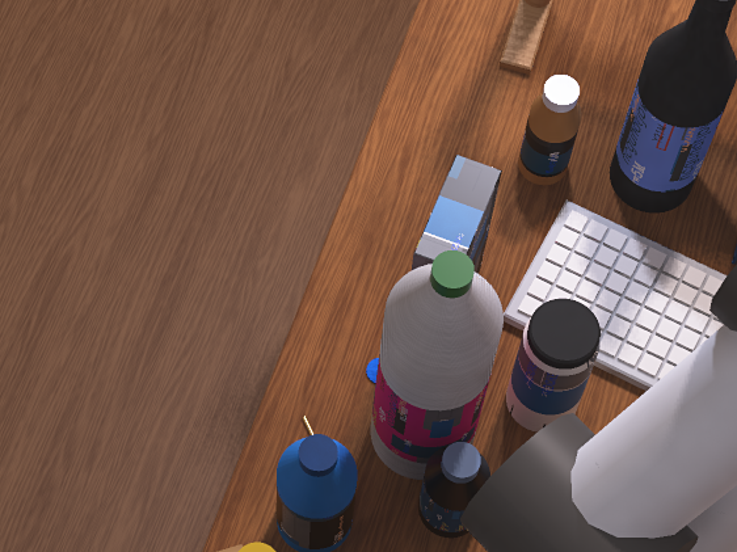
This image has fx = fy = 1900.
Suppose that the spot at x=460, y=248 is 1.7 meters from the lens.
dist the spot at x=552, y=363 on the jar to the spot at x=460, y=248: 0.13 meters.
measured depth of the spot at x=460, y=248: 1.7 meters.
